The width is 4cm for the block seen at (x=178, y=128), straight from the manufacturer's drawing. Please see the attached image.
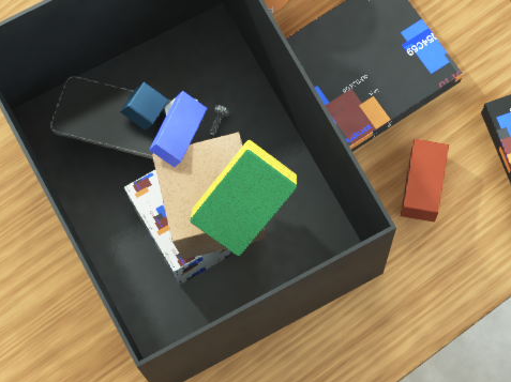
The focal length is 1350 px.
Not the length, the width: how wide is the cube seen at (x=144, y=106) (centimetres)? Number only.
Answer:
4
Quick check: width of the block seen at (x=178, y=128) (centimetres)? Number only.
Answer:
4
